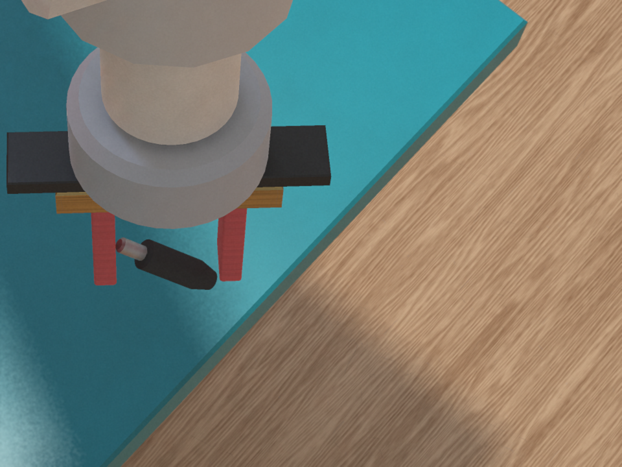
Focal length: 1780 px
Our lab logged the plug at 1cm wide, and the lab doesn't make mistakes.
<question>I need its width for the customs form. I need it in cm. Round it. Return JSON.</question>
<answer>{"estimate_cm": 1}</answer>
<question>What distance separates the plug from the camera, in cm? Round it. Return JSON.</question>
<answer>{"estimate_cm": 57}</answer>
